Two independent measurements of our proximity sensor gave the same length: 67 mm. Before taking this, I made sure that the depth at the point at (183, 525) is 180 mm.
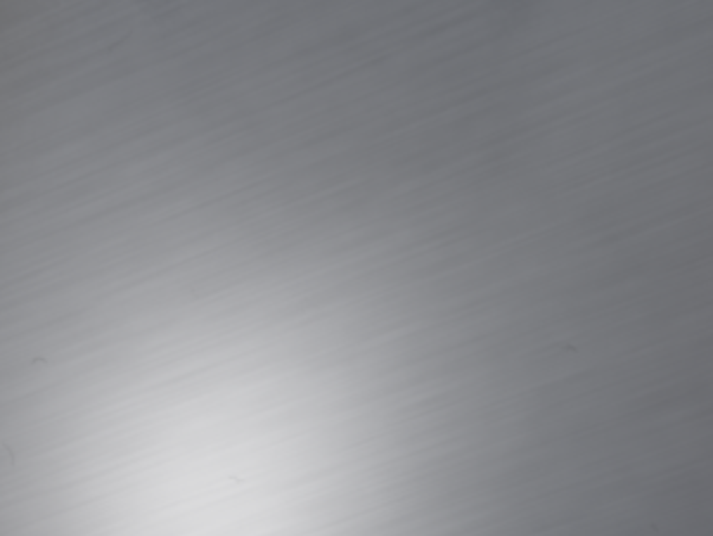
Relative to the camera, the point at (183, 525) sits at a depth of 180 mm.
